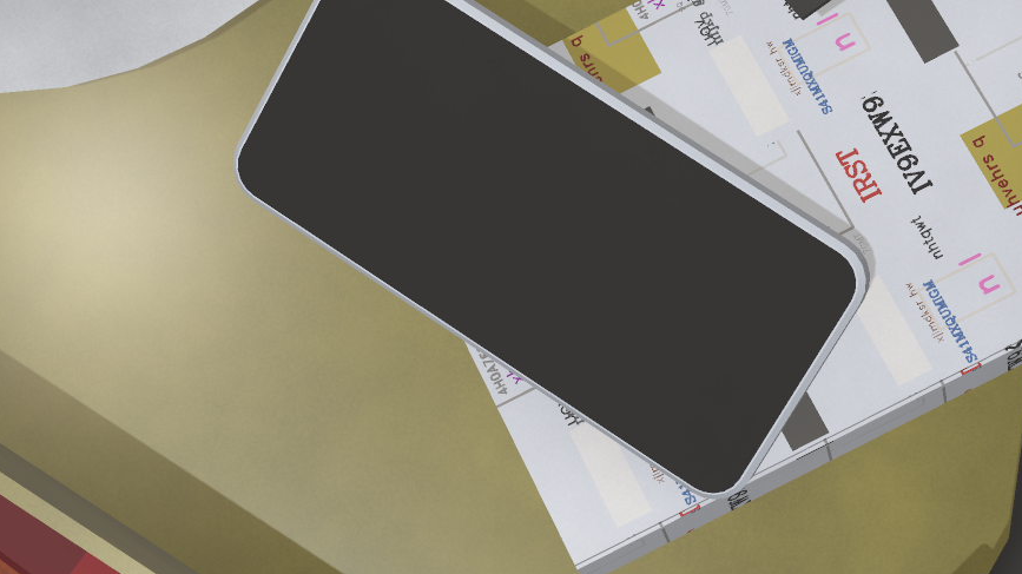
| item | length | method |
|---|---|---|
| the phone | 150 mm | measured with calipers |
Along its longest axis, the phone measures 150 mm.
